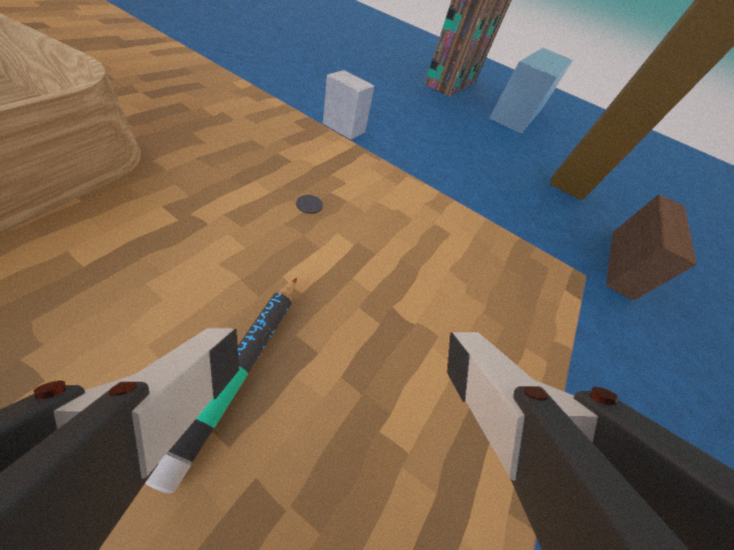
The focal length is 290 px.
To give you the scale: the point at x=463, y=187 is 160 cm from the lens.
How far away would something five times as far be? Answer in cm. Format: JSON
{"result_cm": 800}
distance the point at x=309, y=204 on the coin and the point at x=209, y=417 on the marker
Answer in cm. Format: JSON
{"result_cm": 14.4}
